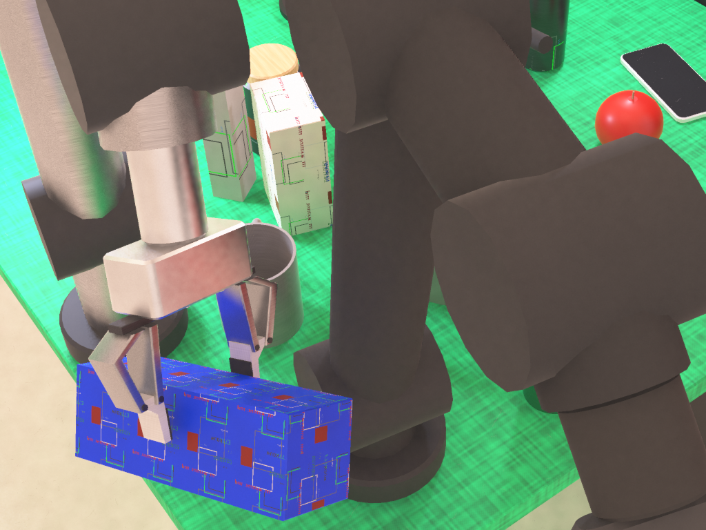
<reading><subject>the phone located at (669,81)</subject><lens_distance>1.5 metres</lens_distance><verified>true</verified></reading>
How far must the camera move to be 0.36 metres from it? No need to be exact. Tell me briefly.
That comes to 1.14 metres.
